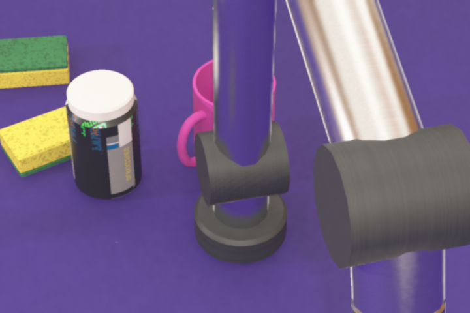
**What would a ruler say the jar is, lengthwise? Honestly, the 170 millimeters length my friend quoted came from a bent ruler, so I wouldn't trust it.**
Looks like 141 millimeters.

